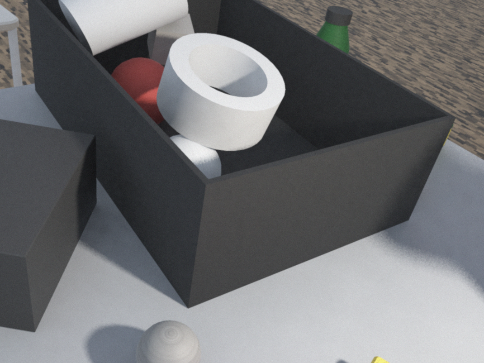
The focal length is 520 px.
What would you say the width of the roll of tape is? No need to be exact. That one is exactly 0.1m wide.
0.1m.
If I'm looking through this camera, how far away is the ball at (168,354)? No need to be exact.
0.31m.
